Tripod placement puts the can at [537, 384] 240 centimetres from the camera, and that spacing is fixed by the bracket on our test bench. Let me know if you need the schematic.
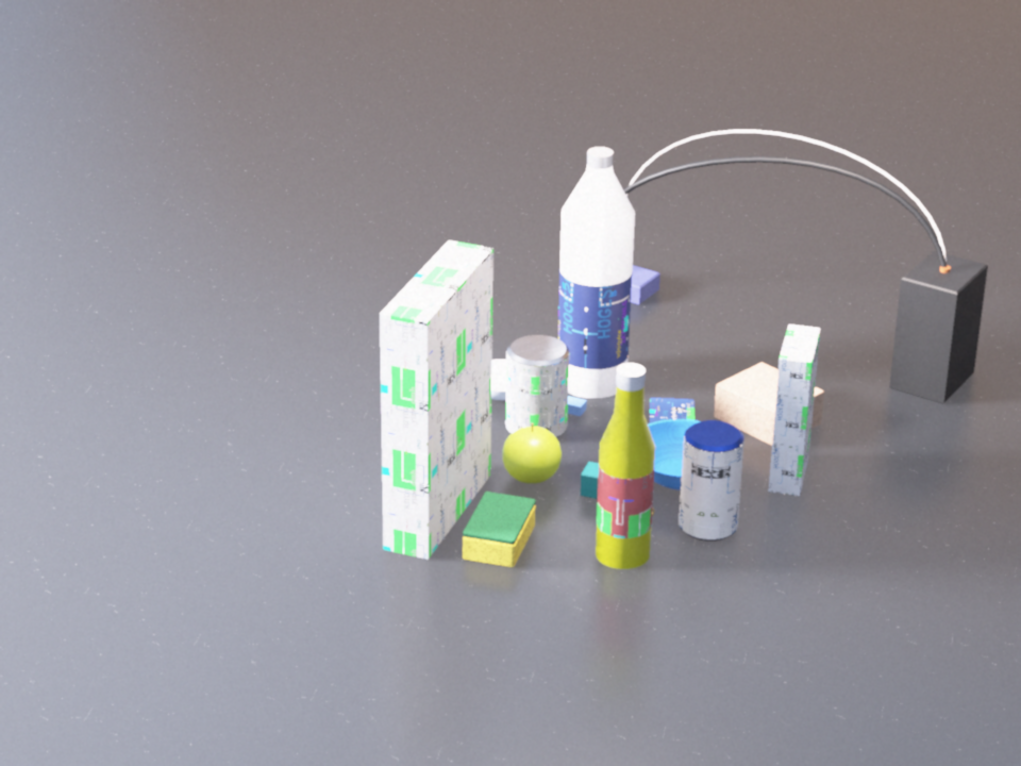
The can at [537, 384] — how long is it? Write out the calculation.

Depth ≈ 240.0 cm (as stated)
Endpoints: (537, 335), (537, 426)
Apparent size = 426 − 335 = 91 px
Focal length ≈ 2240 px
Real size = depth × apparent size / focal length = 240.0 × 91 / 2240 = 9.8 cm
